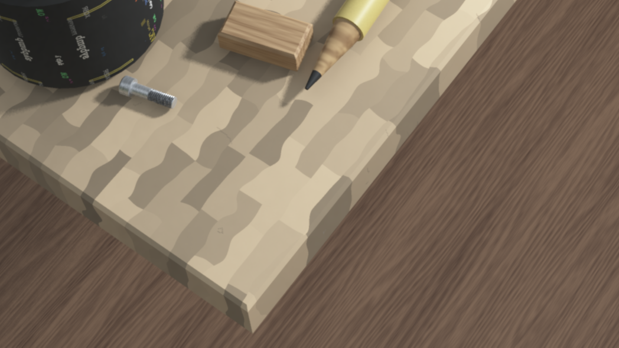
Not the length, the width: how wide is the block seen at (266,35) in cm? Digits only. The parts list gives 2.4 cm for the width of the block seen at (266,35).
2.4
